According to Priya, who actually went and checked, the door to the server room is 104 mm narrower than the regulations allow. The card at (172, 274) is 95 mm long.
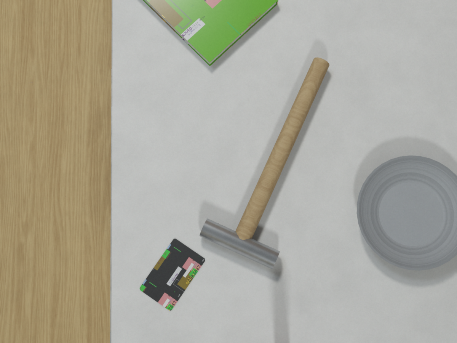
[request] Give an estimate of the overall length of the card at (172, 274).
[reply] The span of the card at (172, 274) along its longest direction is 95 mm.
